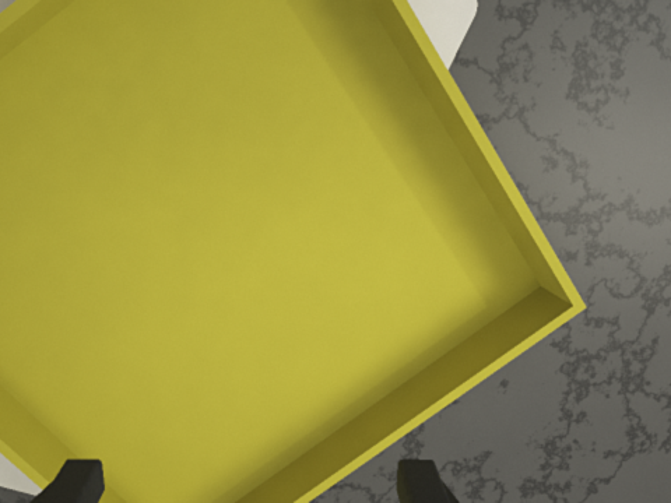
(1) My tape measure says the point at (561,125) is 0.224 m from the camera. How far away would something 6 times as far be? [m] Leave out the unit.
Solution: 1.344
